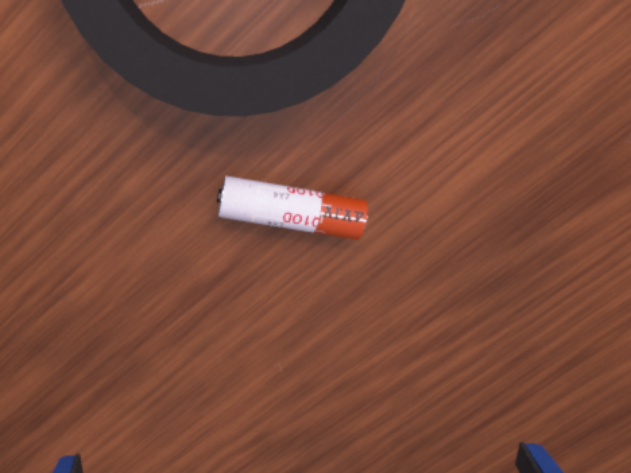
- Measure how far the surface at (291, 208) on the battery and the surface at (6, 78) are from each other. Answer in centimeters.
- Approximately 10.5 centimetres
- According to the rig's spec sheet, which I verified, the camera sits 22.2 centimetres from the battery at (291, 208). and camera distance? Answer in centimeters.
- 22.2 centimetres
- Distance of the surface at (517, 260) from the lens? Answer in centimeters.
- Approximately 25.5 centimetres
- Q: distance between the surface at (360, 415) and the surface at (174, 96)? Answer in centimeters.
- Approximately 15.5 centimetres
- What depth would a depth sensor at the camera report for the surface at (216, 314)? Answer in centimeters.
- Approximately 25 centimetres
